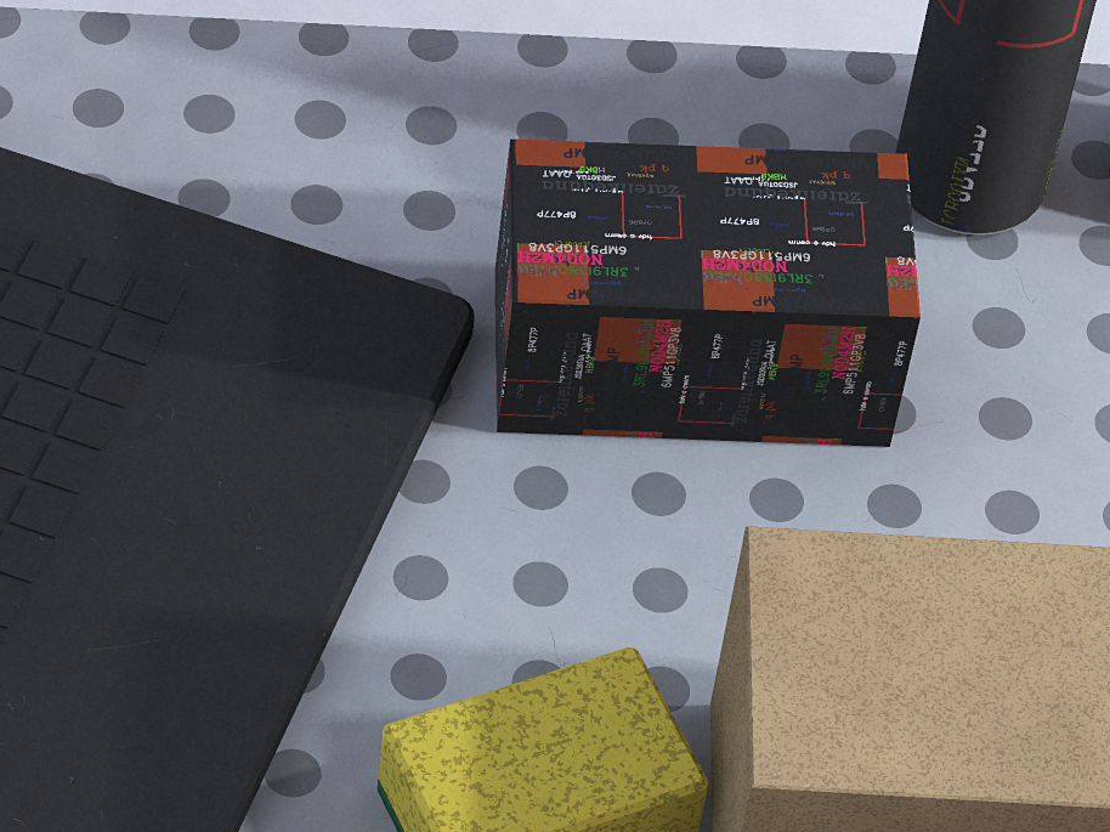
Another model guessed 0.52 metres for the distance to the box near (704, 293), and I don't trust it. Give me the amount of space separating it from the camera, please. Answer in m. Looks like 1.46 metres.
